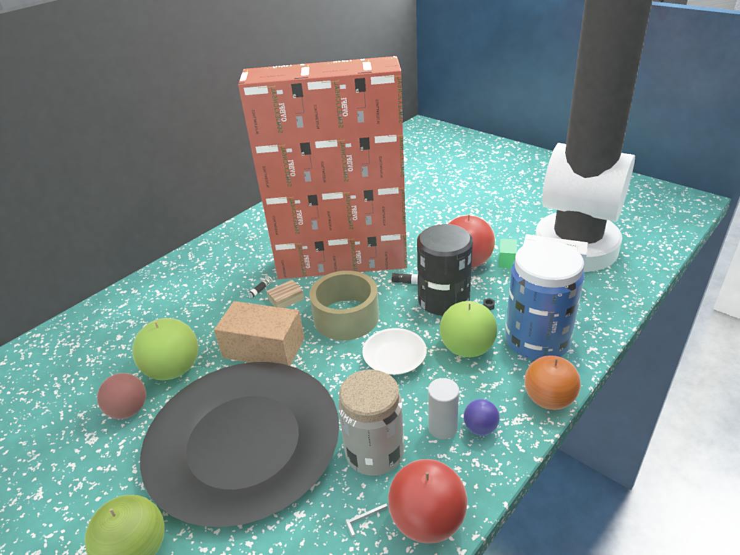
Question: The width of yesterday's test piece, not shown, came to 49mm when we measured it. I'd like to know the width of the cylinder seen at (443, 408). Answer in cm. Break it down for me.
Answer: Distance from the camera: about 63.2 cm
Edges: (428, 408), (457, 408)
Apparent span = 457 - 428 = 29 px
Focal length: about 590 px
Real span = distance from the camera * apparent span / focal length = 63.2 * 29 / 590 = 3.1 cm
